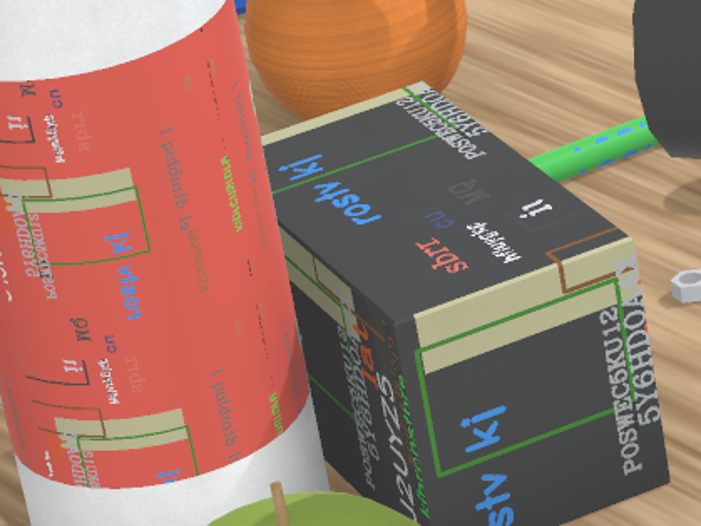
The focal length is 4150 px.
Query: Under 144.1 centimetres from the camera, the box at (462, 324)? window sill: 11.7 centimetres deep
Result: Yes.
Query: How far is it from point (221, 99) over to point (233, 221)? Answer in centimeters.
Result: 3.1 centimetres.
